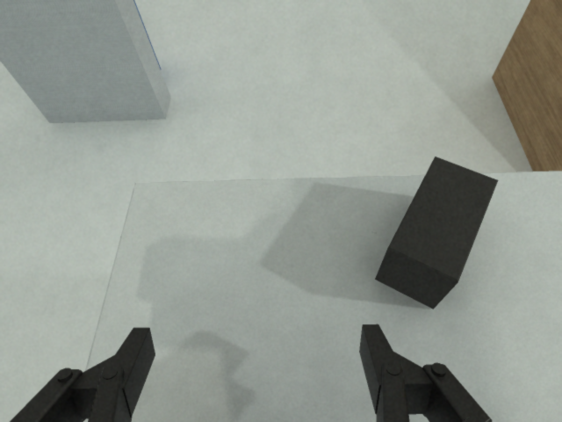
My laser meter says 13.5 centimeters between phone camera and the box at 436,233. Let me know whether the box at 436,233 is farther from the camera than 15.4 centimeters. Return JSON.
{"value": false}
